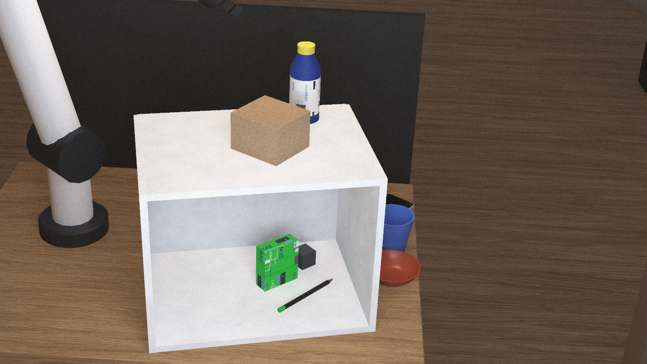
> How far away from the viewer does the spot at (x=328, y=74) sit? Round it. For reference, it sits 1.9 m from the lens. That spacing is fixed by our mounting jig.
1.9 m
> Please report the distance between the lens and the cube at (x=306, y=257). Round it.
Approx. 1.5 m
